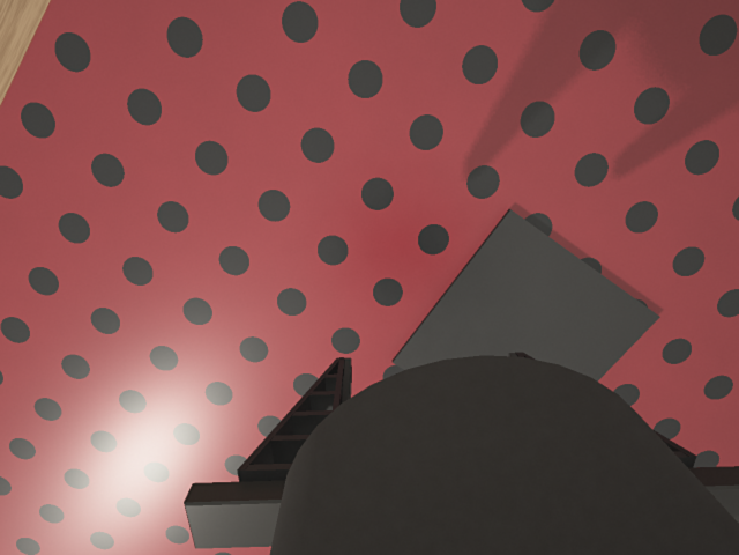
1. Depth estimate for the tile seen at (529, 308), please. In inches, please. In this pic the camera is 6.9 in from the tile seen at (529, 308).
The depth is 6.9 in.
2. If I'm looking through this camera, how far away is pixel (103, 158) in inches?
That's 6.3 in.
